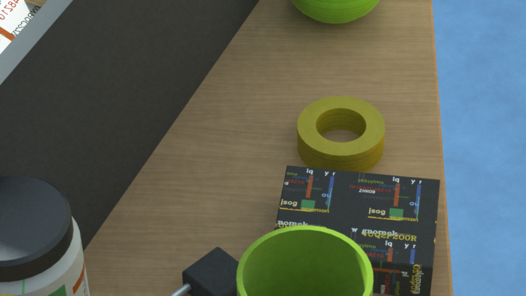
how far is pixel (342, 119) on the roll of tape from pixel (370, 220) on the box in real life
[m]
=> 0.109 m
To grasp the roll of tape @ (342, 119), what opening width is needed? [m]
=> 0.055 m
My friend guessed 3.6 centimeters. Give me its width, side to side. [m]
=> 0.055 m
